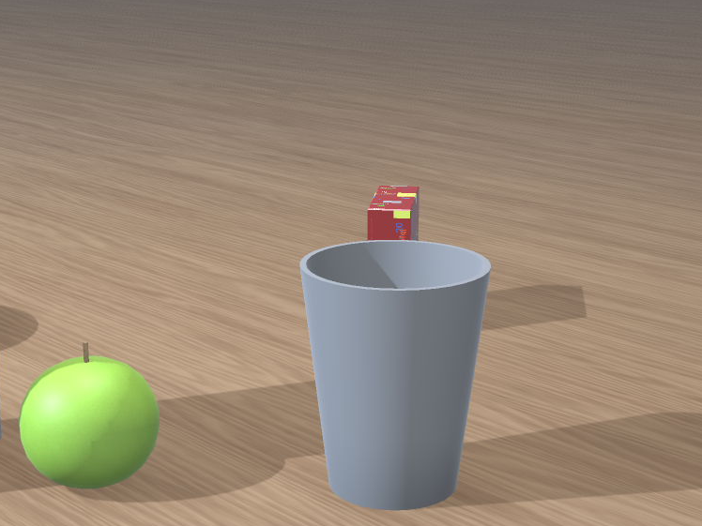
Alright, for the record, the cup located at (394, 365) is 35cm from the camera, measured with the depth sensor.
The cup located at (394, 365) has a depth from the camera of 35cm.
